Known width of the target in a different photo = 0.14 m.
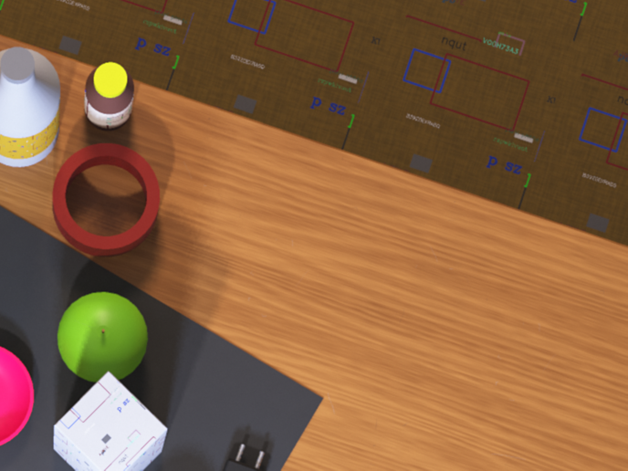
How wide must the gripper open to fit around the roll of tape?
0.1 m
